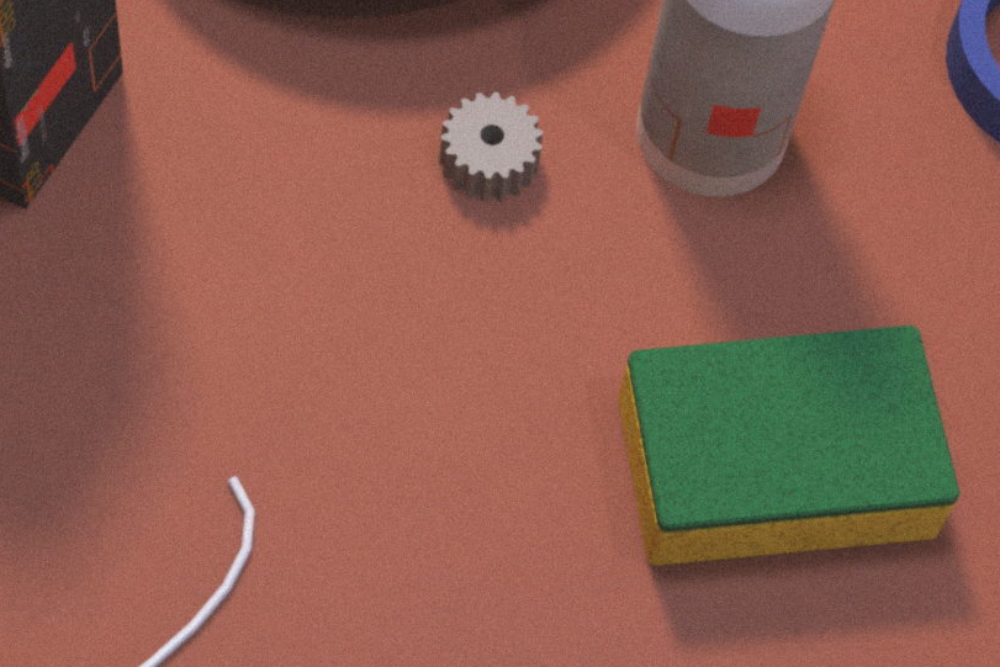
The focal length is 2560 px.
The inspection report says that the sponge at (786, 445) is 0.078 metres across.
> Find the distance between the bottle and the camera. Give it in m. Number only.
0.903
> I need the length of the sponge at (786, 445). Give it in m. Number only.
0.114
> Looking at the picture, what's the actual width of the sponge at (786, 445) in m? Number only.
0.078
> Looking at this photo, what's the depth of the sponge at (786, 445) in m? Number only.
0.919
